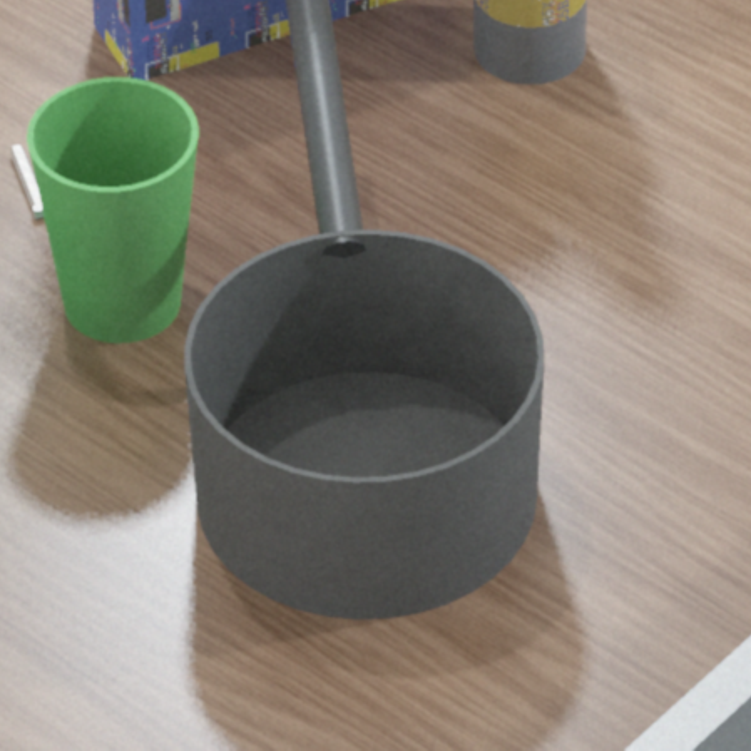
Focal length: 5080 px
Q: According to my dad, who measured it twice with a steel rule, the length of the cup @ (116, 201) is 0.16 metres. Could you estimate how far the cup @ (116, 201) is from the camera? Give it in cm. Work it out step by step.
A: Physical size = 16.0 cm (as stated)
Opposite edges: (112, 77), (112, 342)
Size in pixels = 342 − 77 = 265 px
Distance from the camera = focal length × physical size ÷ size in pixels = 5080 × 16.0 ÷ 265 = 306.7 cm
